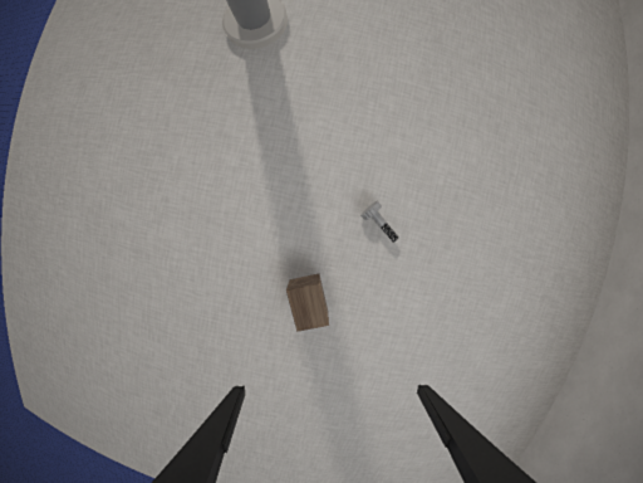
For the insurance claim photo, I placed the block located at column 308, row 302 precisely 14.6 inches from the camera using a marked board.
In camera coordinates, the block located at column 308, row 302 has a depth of 14.6 inches.
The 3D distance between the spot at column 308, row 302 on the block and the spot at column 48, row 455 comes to 107 inches.
